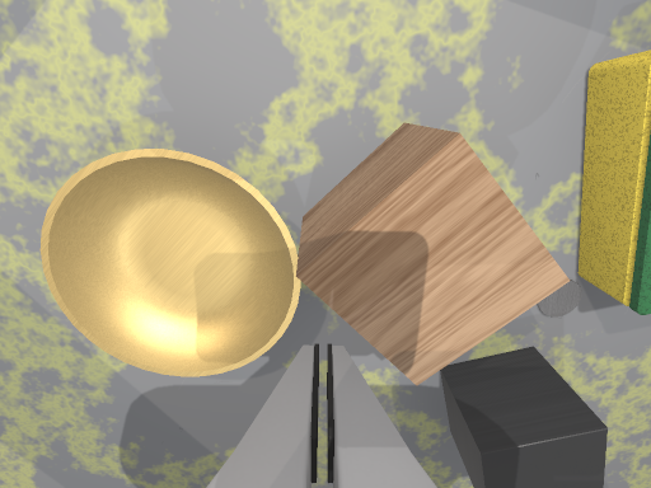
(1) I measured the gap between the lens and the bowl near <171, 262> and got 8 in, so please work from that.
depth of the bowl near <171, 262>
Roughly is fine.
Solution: The depth is 8 in.
